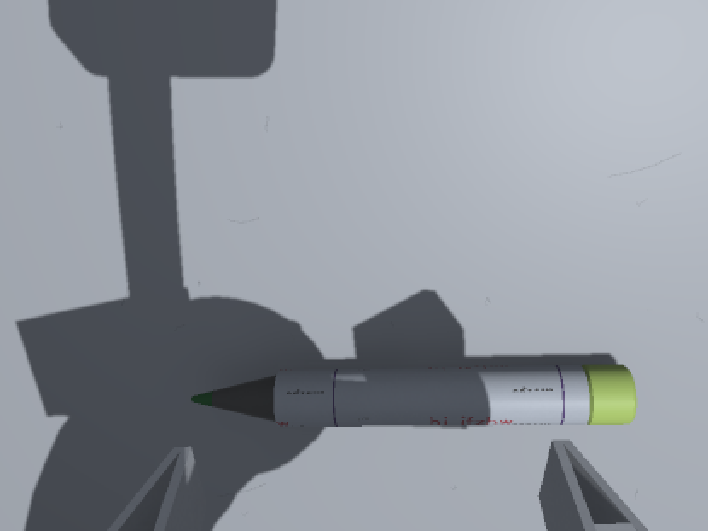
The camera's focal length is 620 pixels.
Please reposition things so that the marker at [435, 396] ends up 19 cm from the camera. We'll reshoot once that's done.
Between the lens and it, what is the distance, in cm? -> 16
